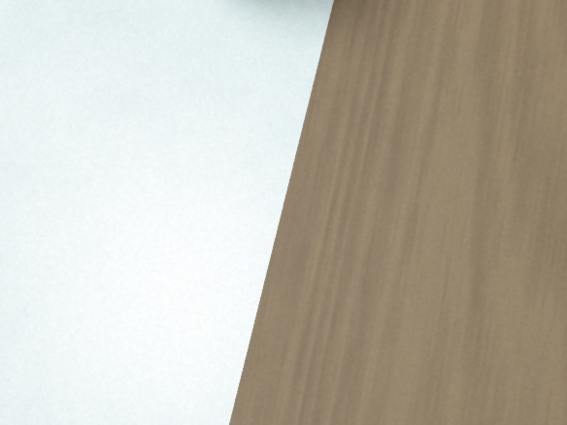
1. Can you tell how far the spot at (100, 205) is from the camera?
78.3 centimeters.
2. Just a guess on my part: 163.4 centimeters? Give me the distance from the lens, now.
Around 78.3 centimeters.
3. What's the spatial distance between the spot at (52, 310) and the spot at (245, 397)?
It comes to 9.8 centimeters.
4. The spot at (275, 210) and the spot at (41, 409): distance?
Just about 14 centimeters.
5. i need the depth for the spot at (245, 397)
74.3 centimeters, roughly.
